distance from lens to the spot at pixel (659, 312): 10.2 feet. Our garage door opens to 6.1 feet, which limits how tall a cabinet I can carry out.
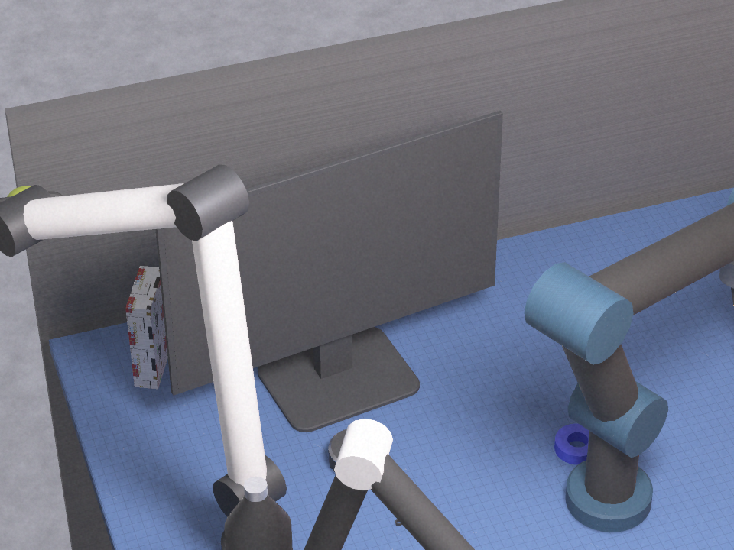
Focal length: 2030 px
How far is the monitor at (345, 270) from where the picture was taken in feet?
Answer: about 9.4 feet
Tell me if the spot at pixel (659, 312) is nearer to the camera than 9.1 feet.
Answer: no
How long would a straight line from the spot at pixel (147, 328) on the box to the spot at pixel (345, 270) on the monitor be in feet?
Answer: about 1 foot
